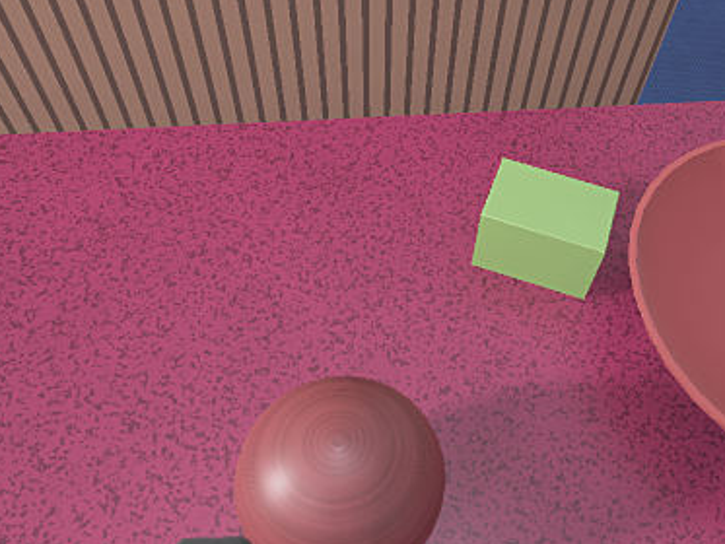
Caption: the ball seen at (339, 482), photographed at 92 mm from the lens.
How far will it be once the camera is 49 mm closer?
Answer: 43 mm
